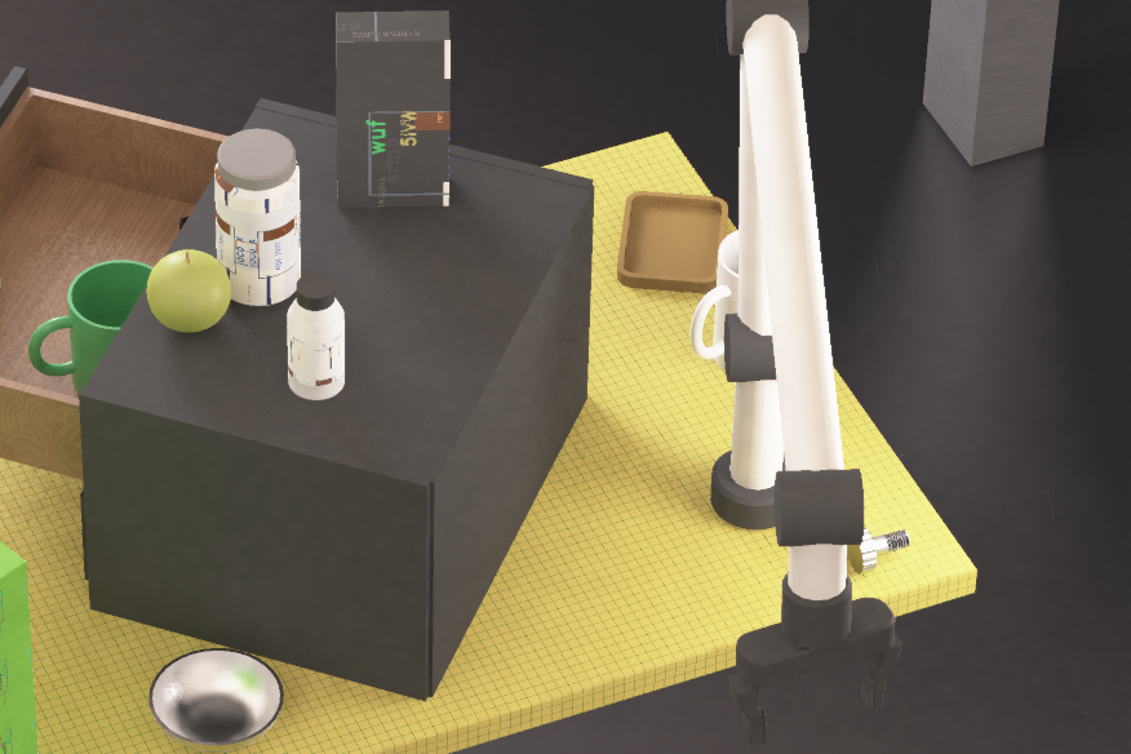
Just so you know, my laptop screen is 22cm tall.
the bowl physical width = 11cm
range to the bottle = 432cm
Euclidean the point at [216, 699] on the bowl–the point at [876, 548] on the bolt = 55cm
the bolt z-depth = 454cm
